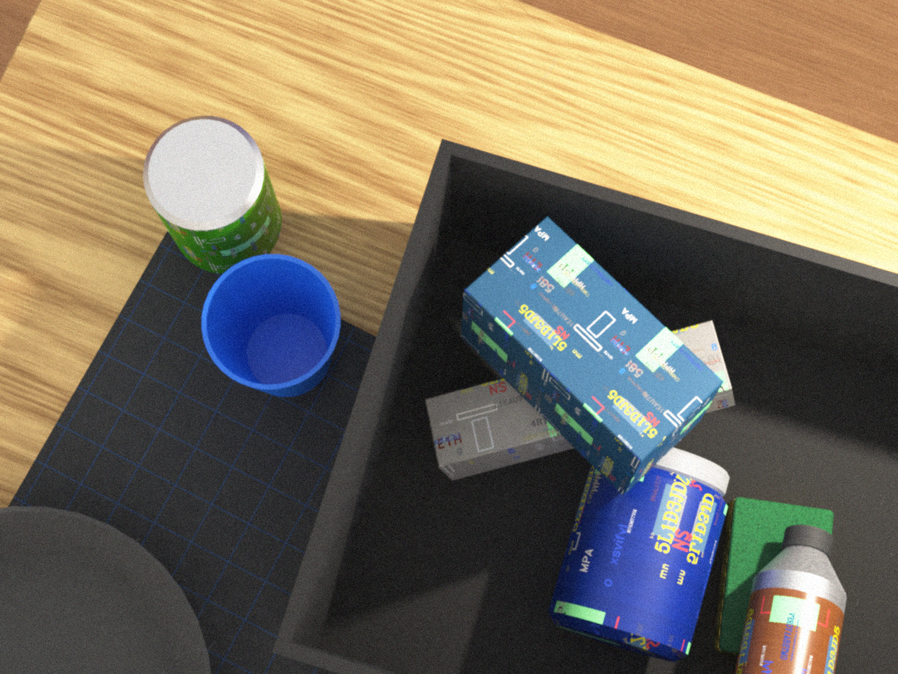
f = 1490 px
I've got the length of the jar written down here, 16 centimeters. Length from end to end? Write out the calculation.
True size = 16.0 cm (from the question)
So the length is 16.0 cm.
